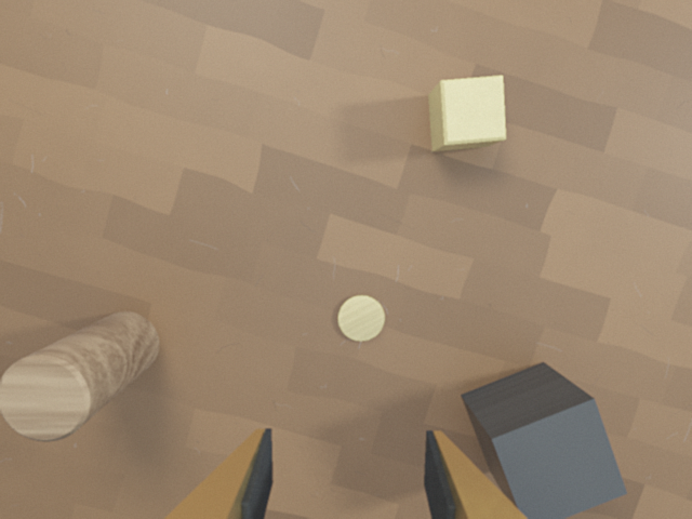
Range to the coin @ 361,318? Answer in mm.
233 mm
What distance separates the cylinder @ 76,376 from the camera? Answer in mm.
162 mm
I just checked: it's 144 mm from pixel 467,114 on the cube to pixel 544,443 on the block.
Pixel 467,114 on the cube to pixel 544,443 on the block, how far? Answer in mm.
144 mm
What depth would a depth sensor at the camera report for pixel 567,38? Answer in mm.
222 mm
